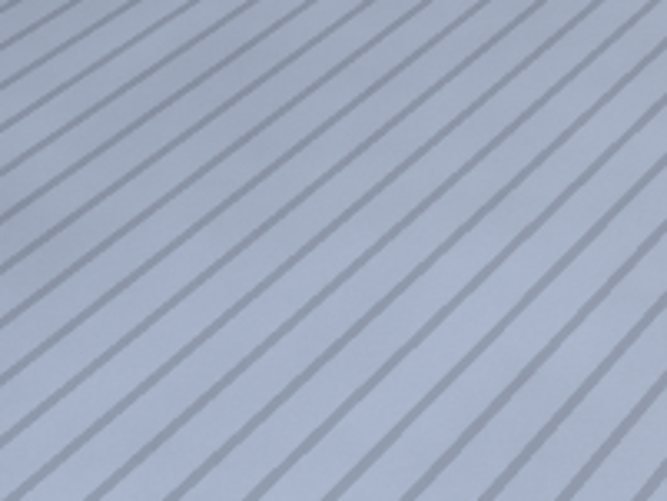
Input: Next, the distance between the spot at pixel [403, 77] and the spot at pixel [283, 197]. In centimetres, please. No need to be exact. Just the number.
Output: 4
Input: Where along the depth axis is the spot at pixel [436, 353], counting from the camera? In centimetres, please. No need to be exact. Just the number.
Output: 20
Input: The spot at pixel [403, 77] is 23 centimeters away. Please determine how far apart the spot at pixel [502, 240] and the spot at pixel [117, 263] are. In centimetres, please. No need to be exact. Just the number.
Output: 7
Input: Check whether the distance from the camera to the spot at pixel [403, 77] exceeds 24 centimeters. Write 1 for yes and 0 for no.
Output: 0
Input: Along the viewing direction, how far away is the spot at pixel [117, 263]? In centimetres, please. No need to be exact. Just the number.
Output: 20
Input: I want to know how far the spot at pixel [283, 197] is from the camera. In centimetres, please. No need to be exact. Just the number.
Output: 21
